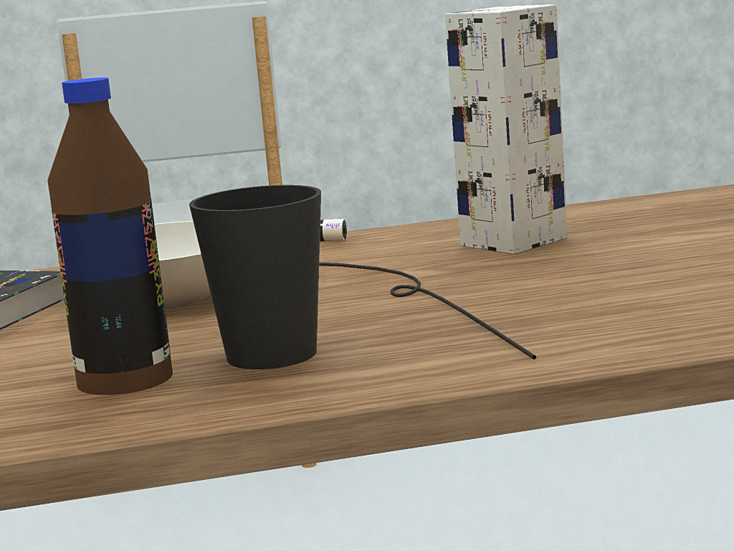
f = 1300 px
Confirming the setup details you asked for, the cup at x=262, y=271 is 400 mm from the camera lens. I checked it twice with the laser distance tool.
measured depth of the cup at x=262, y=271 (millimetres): 400
